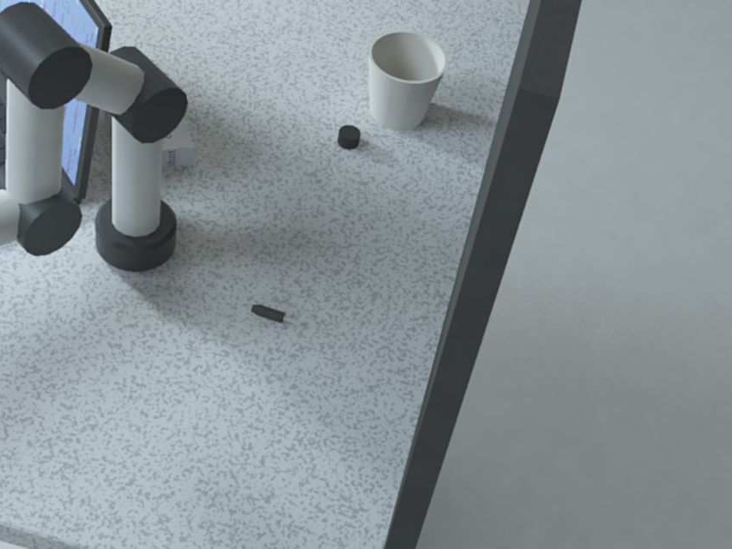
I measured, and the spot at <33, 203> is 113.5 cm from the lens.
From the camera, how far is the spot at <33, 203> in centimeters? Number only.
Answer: 113.5
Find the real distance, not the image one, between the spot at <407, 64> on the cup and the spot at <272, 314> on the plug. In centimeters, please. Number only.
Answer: 35.4
